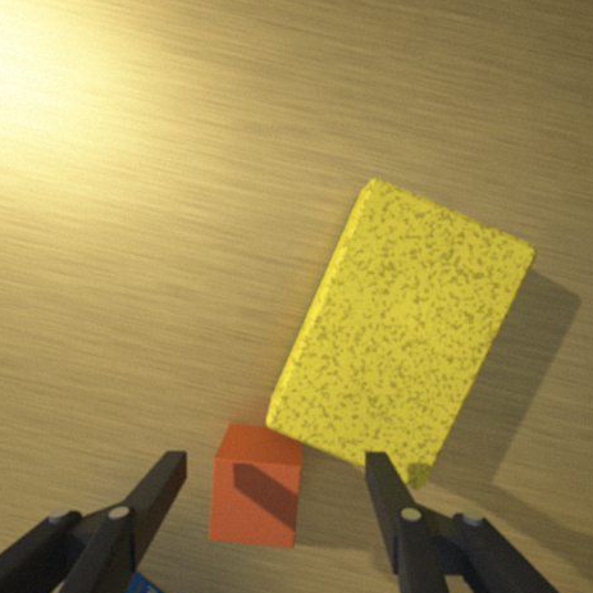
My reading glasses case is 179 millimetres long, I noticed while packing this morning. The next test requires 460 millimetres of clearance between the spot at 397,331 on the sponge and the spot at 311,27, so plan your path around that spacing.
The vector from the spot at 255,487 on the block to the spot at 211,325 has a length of 73 millimetres.
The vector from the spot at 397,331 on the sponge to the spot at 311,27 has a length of 137 millimetres.
